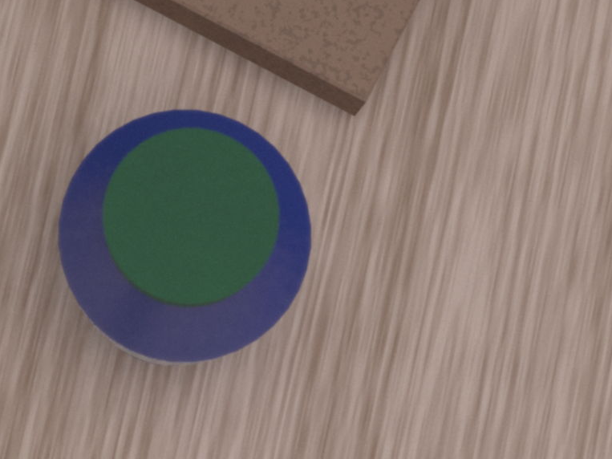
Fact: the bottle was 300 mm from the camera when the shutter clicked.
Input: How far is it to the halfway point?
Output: 150 mm
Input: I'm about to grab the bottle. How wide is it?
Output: 51 mm
